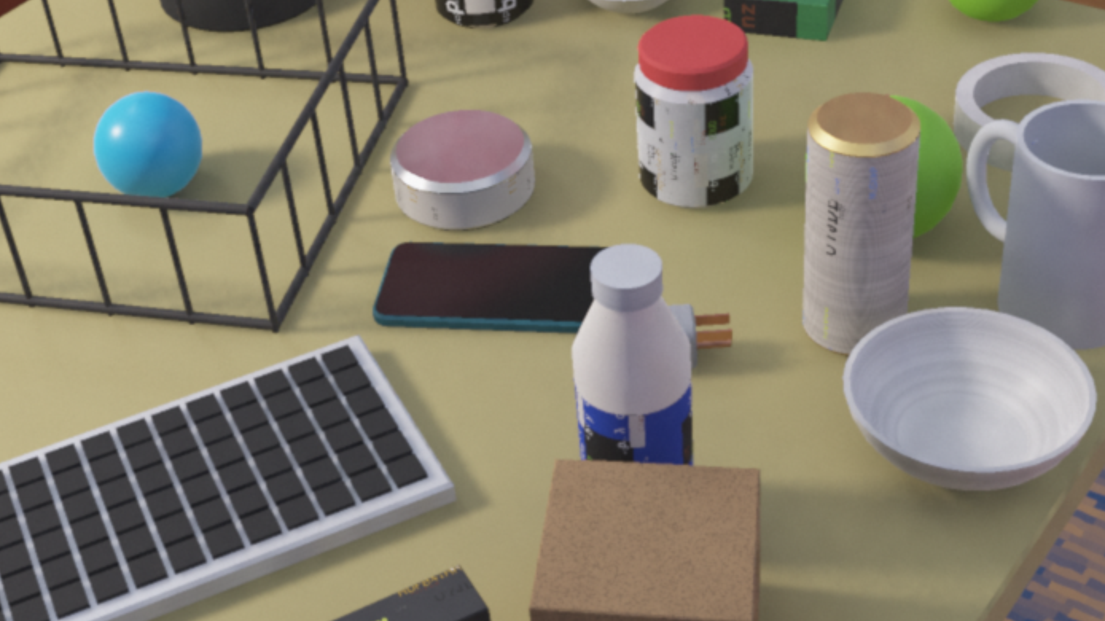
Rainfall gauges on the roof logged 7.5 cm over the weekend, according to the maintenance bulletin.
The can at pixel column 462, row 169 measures 8.2 cm across.
